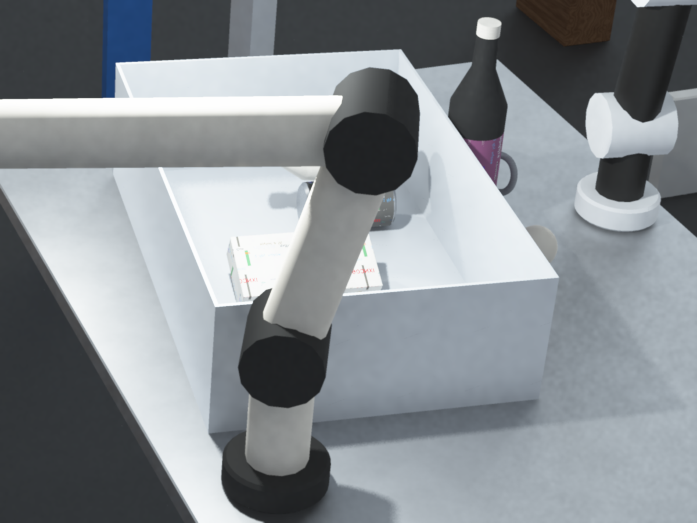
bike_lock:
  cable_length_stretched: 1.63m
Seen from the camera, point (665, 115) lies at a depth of 2.55m.
